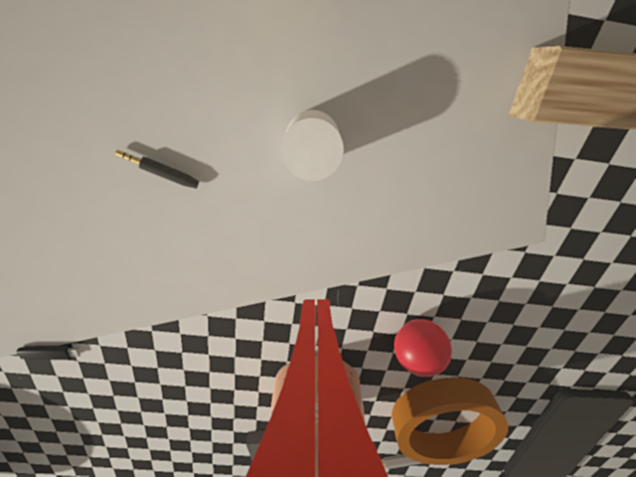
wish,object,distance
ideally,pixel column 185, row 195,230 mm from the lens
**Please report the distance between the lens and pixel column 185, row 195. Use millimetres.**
I'd say 194 mm.

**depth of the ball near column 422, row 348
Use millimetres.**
About 215 mm.

